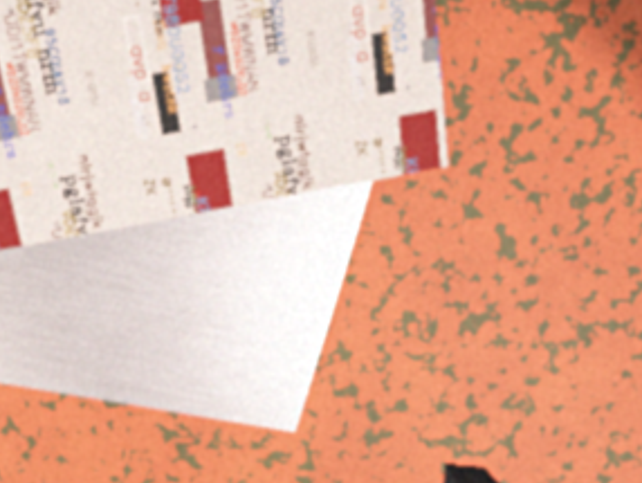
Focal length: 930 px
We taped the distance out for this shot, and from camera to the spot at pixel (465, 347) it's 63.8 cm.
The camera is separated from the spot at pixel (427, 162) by 58.3 cm.
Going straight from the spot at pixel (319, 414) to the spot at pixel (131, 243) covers 17.6 cm.
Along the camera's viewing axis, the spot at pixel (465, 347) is 63.8 cm out.
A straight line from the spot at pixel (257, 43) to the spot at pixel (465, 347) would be 24.8 cm long.
